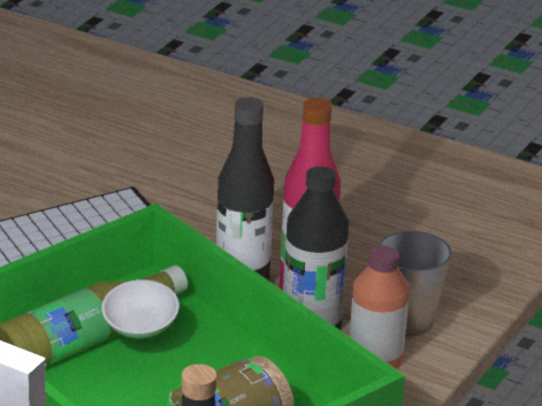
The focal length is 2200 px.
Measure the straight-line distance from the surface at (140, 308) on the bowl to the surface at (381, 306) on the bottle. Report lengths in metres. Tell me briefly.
Close to 0.25 m.
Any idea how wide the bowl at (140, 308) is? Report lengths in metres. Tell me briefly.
roughly 0.08 m
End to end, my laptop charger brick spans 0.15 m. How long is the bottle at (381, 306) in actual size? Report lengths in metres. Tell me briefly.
It's about 0.12 m long.
